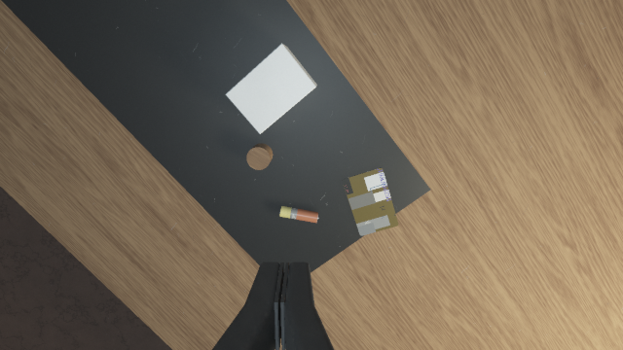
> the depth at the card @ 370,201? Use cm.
44 cm.
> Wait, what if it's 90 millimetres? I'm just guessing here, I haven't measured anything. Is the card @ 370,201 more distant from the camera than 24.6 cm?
Yes.
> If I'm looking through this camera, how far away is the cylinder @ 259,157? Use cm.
40.4 cm.
